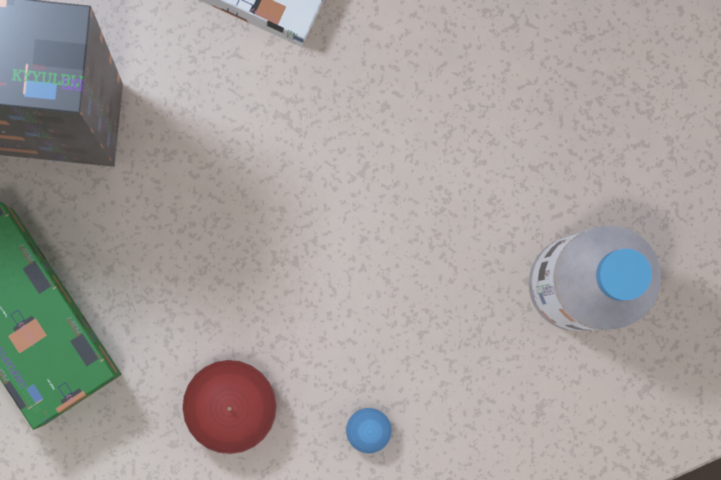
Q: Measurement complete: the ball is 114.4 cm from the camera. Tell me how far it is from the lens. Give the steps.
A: Depth ≈ 114.4 cm (your figure)
No estimate is needed, so the answer is 114.4 cm.
